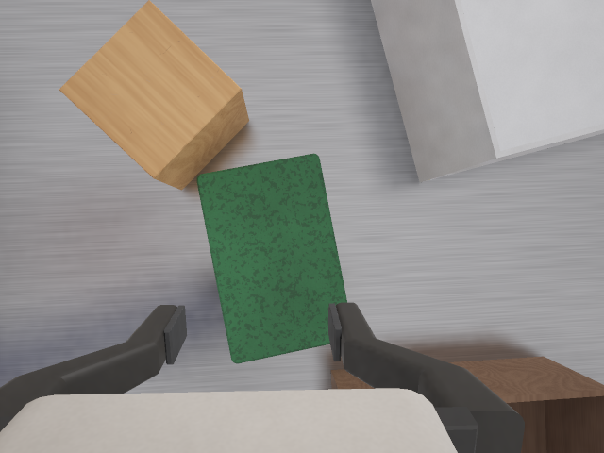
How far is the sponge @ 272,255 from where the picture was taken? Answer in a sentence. The distance from the camera to the sponge @ 272,255 is 21 cm.
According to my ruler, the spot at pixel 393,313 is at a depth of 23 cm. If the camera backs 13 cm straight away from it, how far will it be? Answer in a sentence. It works out to 36 cm.
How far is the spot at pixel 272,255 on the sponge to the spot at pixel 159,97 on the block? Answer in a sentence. From the spot at pixel 272,255 on the sponge to the spot at pixel 159,97 on the block it is 9 cm.
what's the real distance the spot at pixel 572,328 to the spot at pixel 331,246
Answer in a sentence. The direct distance between the spot at pixel 572,328 and the spot at pixel 331,246 works out to 15 cm.
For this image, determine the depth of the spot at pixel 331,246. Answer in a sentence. The camera sees the spot at pixel 331,246 at a depth of 20 cm.
